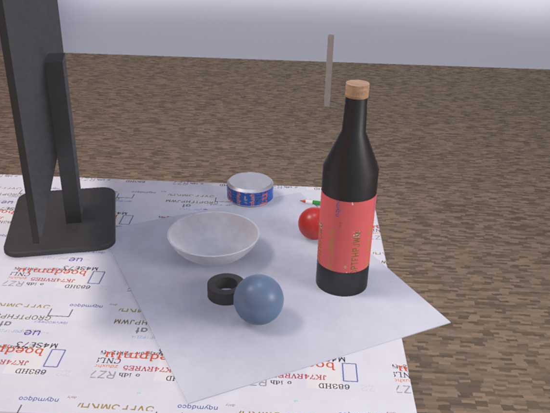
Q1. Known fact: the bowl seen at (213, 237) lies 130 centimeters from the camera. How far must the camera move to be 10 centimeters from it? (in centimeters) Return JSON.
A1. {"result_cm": 120}

